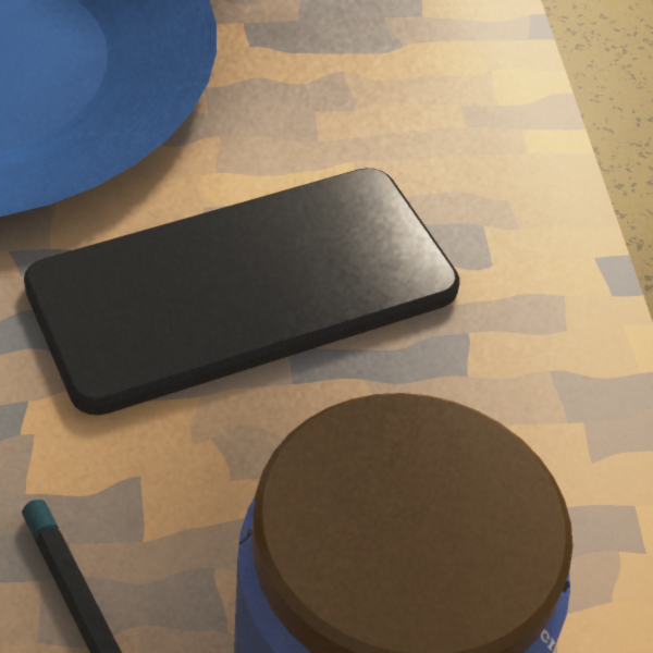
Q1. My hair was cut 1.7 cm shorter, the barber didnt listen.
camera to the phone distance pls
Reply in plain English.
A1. Seen from the camera, the phone lies at a depth of 46.8 cm.

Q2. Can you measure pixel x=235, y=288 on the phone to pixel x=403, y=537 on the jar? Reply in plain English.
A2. Going straight from pixel x=235, y=288 on the phone to pixel x=403, y=537 on the jar covers 17.7 cm.

